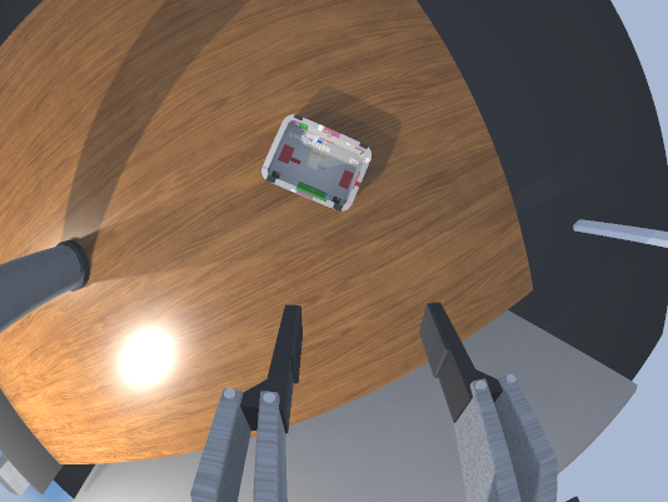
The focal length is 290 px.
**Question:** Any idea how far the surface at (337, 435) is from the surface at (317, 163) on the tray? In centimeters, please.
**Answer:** about 55.2 centimetres

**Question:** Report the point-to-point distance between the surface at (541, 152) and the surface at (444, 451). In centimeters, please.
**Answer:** about 182.4 centimetres

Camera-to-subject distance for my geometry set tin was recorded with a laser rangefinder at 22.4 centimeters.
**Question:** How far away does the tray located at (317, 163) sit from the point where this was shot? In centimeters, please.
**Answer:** about 38.8 centimetres

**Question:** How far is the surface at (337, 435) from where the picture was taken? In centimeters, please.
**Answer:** about 54.3 centimetres

